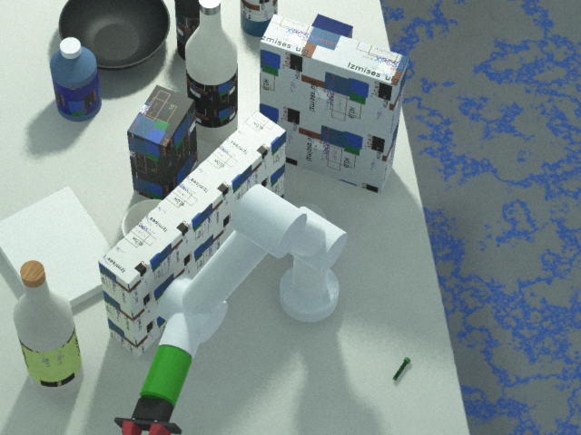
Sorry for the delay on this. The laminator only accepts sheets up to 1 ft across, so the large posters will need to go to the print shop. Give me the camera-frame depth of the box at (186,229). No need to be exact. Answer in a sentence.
In camera coordinates, the box at (186,229) has a depth of 7 ft.
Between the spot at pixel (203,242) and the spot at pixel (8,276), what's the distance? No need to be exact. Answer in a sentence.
Going straight from the spot at pixel (203,242) to the spot at pixel (8,276) covers 1 ft.
